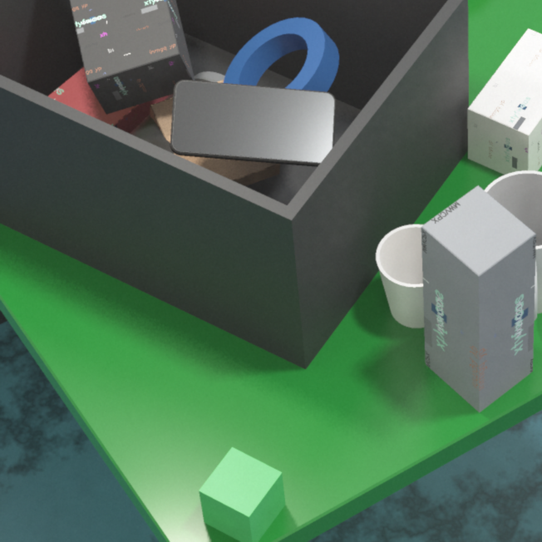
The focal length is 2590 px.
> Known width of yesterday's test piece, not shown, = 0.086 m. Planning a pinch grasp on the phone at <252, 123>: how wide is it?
The phone at <252, 123>: about 0.07 m.
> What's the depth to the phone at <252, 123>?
Roughly 2.32 m.
